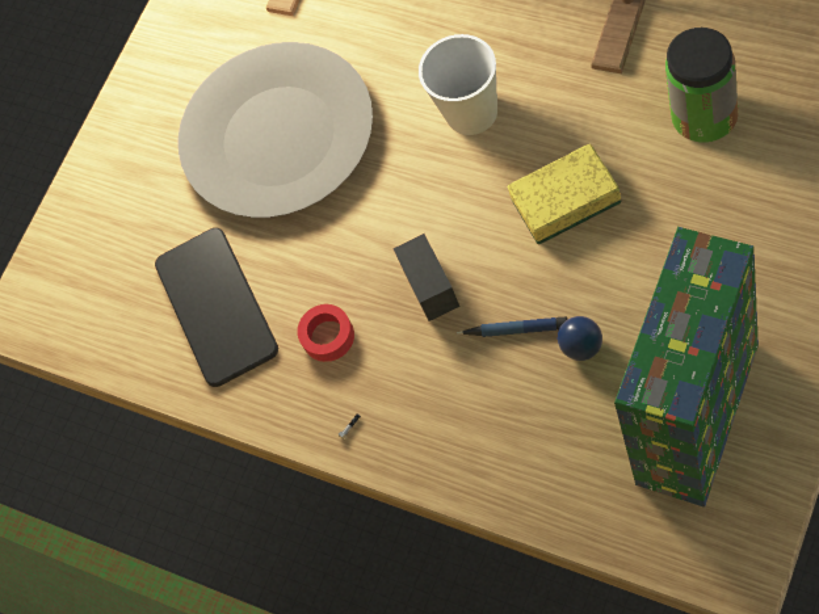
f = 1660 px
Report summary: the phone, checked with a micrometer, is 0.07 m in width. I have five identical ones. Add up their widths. 0.35 m
